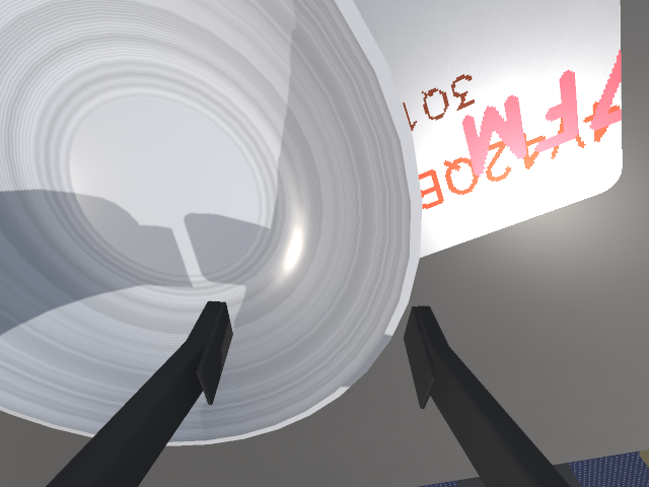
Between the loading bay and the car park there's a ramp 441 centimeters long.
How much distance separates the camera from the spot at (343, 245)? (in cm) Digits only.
12

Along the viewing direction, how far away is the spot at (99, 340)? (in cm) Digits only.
15

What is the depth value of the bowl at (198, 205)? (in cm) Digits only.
14

